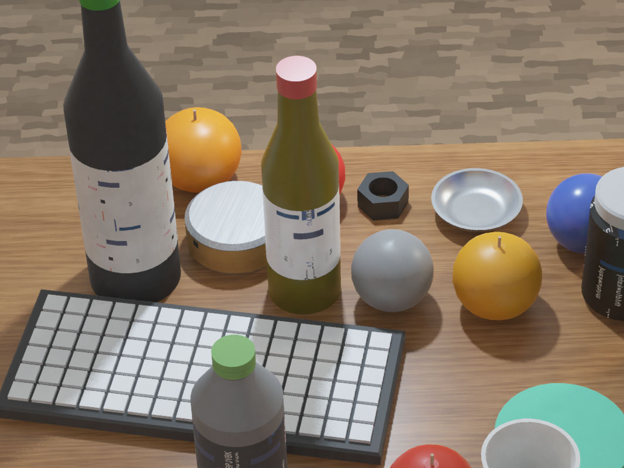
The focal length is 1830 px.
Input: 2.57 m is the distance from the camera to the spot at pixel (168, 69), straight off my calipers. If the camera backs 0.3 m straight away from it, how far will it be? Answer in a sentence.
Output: Going by the figure you gave, it's 2.87 m.
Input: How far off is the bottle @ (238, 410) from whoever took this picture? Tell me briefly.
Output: Depth: 1.09 m.
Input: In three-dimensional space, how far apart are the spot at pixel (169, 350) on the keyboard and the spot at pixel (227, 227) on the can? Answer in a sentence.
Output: It comes to 0.11 m.
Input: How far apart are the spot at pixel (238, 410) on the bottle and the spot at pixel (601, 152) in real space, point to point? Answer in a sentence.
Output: It comes to 0.45 m.
